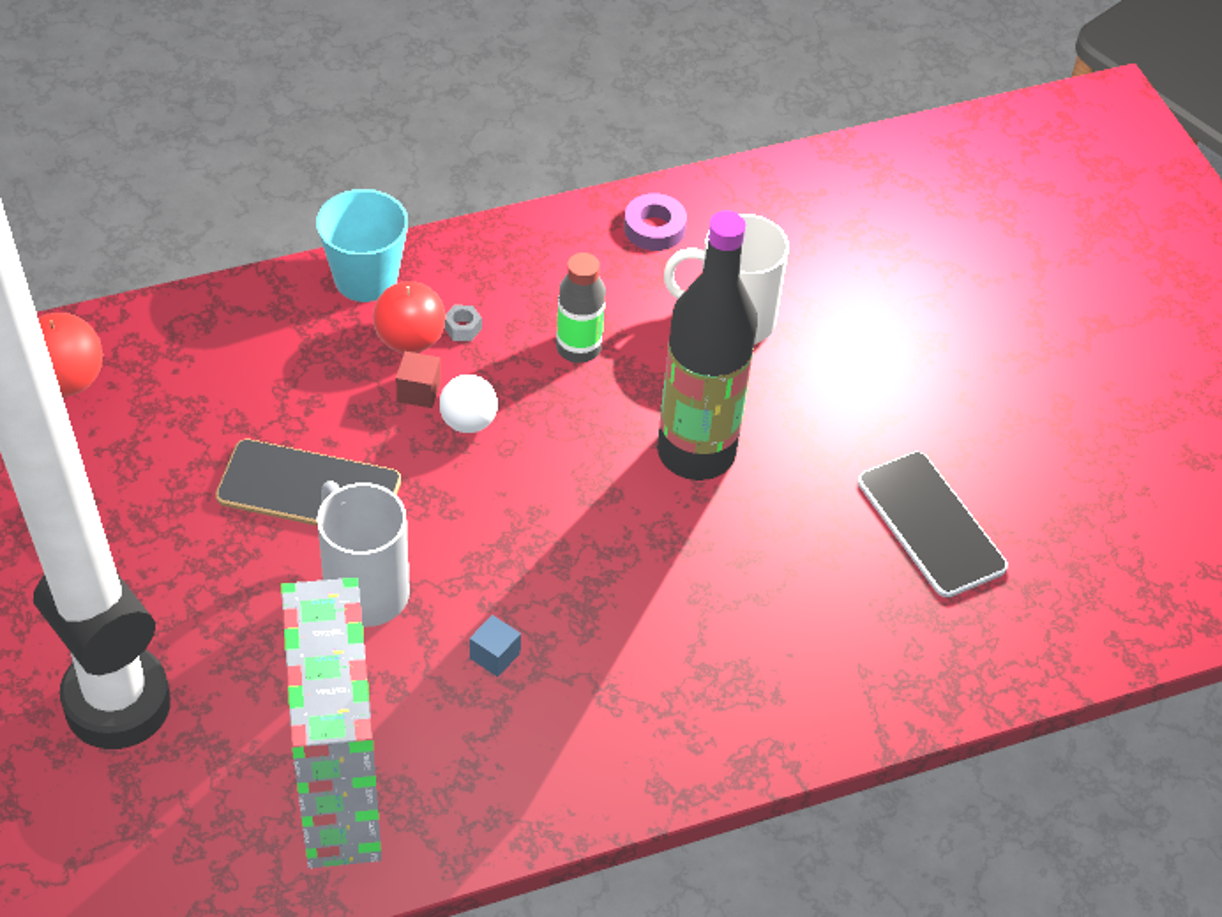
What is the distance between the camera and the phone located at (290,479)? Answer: 1.97 meters
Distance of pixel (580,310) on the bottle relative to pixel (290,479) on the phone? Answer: 0.32 meters
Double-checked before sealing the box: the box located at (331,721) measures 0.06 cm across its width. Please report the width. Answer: I think there's been a mix-up: it looks like 0.06 meters, not 0.06 cm.
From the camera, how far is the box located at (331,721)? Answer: 1.6 meters
